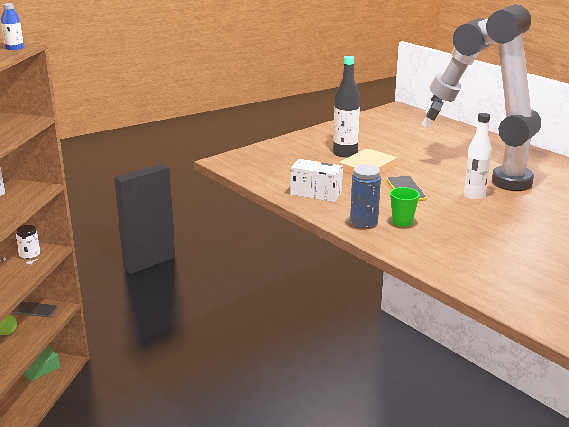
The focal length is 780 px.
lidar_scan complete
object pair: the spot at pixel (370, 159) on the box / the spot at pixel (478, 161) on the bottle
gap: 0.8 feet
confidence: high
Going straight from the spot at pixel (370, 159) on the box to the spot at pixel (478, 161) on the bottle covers 0.8 feet.
